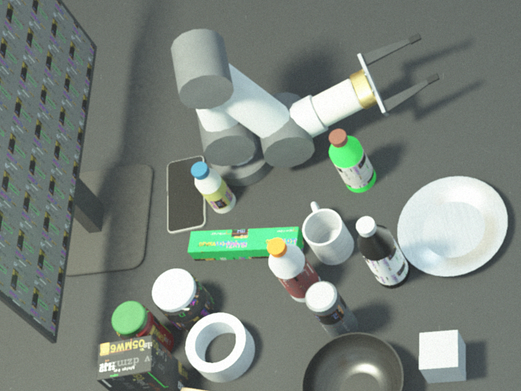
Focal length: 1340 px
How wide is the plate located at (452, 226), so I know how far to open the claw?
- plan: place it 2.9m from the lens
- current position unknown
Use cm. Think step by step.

Distance ~ 226.7 cm
Edges: (400, 245), (504, 206)
Apparent size = sqrt((504 - 400)**2 + (245 - 206)**2) = 111 px
True size = distance * apparent size / focal length = 226.7 * 111 / 1340 = 18.8 cm
